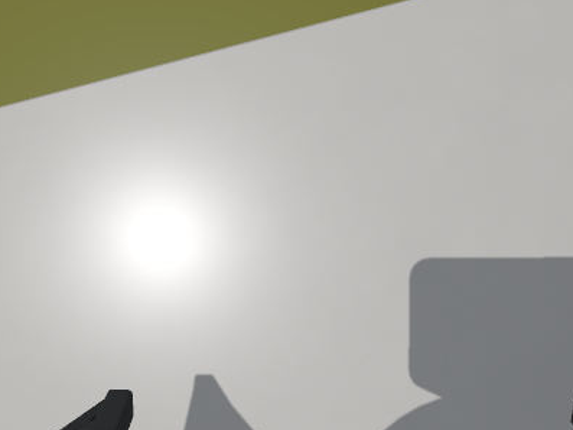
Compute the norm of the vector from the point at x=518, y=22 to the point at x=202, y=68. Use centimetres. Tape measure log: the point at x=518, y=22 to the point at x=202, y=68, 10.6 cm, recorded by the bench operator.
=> 10.6 cm
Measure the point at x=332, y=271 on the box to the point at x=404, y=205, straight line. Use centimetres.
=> 3.2 cm
